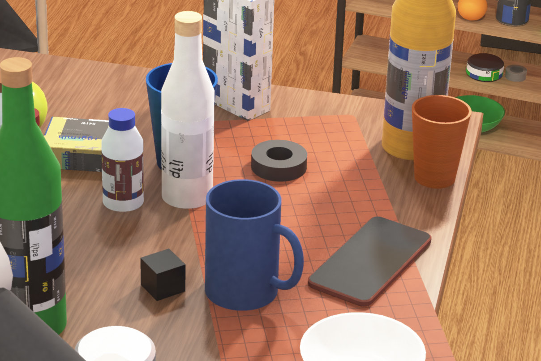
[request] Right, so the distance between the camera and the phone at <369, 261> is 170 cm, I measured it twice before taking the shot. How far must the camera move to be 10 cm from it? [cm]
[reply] 160
